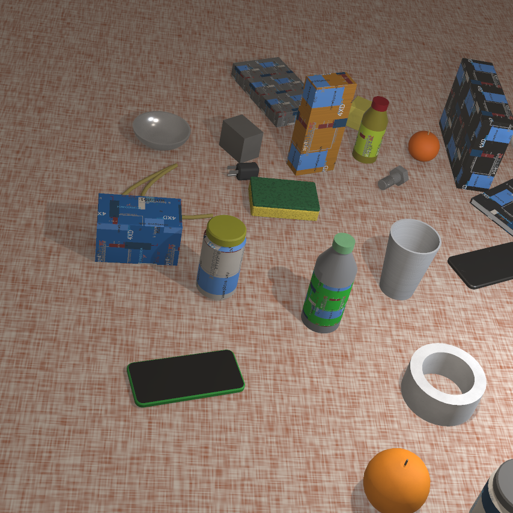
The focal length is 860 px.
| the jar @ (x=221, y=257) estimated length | 0.13 metres |
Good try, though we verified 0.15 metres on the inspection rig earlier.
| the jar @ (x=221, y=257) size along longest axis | 0.15 metres |
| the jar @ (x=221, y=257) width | 0.07 metres |
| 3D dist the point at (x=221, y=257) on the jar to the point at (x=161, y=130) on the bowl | 0.5 metres |
